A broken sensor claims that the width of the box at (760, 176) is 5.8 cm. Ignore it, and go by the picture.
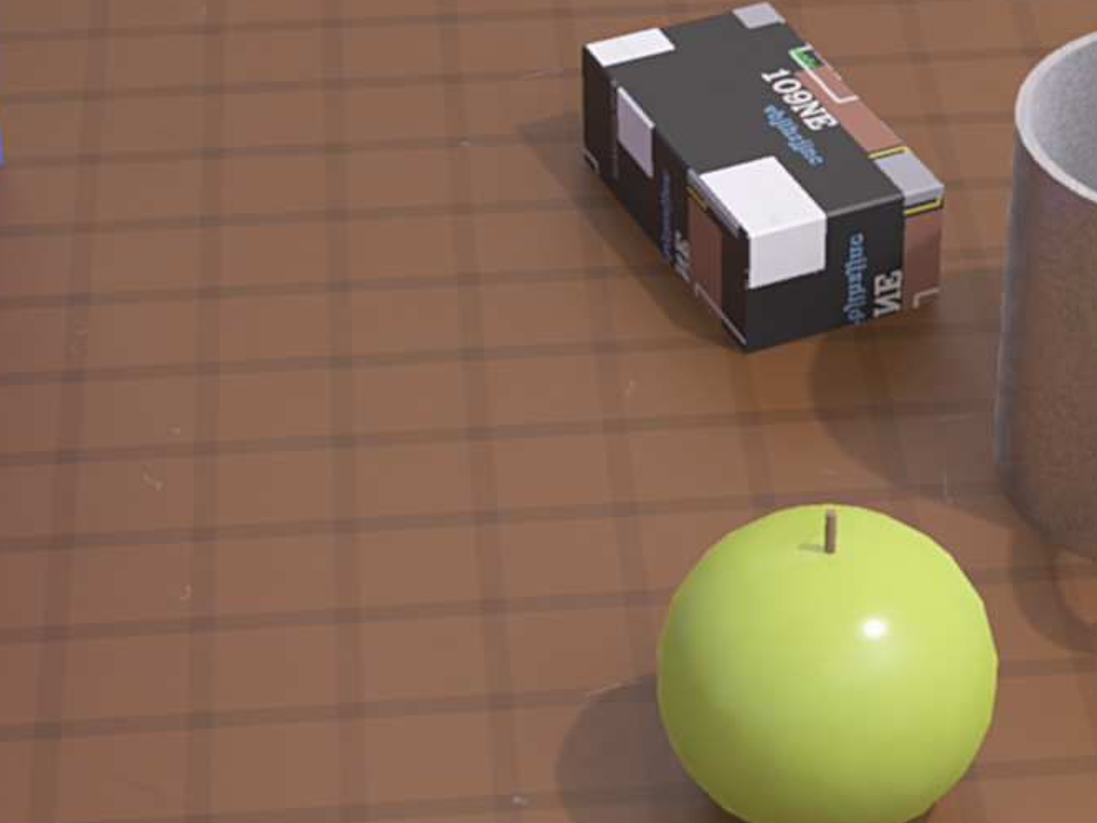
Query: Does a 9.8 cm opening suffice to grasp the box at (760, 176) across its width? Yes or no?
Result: Yes
